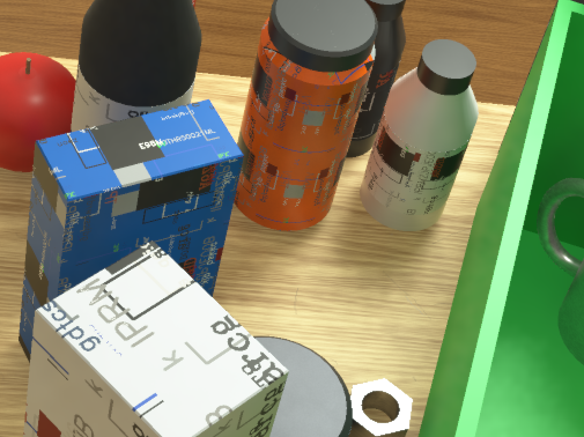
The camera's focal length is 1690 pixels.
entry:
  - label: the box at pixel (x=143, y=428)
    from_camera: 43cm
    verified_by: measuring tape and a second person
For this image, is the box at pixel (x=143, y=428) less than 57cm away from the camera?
yes

